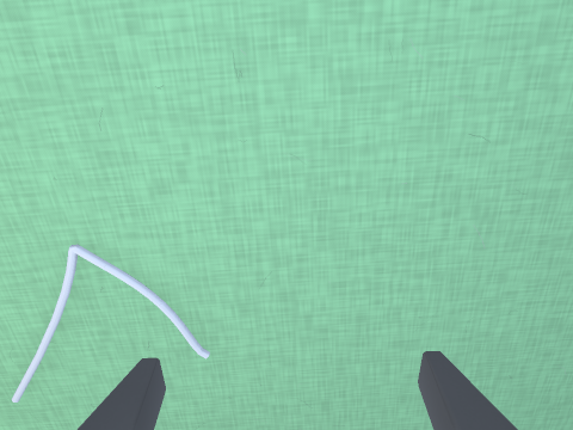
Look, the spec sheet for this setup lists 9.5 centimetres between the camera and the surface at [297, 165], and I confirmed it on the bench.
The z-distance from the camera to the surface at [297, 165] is 9.5 centimetres.
